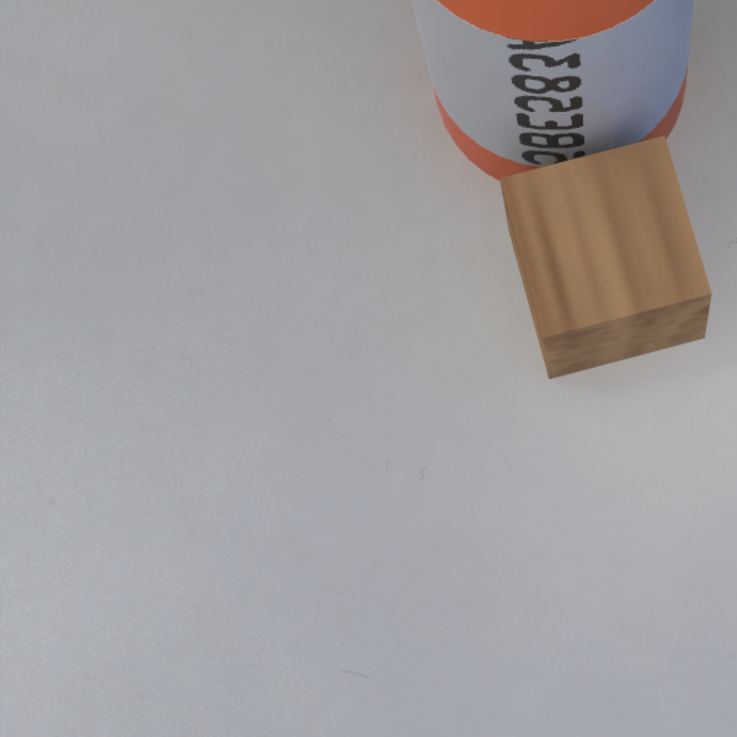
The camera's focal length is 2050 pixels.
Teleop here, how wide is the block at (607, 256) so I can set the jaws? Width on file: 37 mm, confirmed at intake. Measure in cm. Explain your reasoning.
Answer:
Real span = 3.7 cm, as given
There's nothing to calculate: the width is 3.7 cm.
